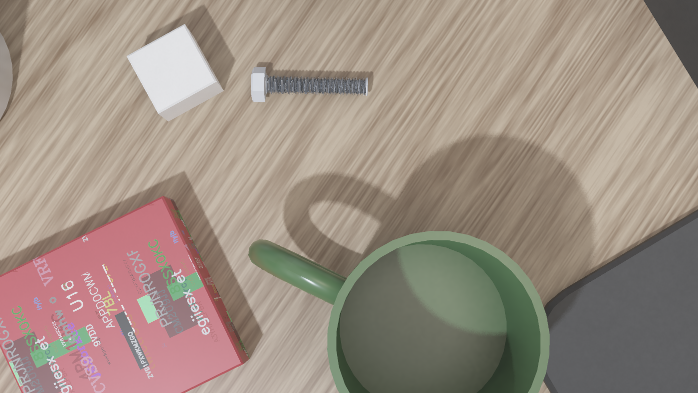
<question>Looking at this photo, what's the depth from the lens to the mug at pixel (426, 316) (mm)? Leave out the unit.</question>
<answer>475</answer>
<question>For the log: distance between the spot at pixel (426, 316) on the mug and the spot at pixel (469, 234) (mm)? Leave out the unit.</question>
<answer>38</answer>
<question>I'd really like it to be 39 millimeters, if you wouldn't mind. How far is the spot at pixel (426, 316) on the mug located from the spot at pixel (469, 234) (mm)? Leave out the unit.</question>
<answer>38</answer>
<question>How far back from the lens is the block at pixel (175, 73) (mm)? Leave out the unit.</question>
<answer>459</answer>
